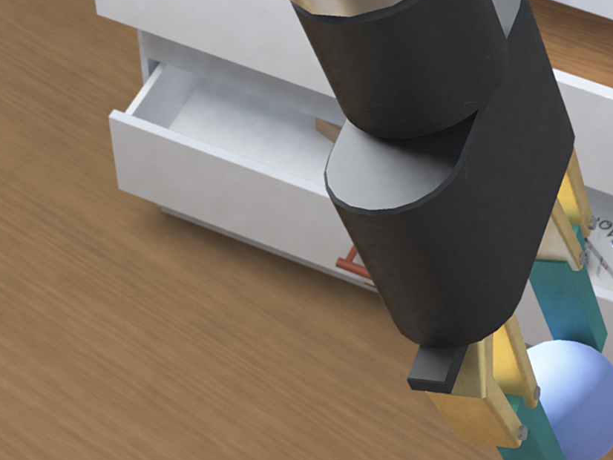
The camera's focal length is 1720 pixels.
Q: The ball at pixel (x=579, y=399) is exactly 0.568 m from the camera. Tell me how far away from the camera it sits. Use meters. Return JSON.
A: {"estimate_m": 0.568}
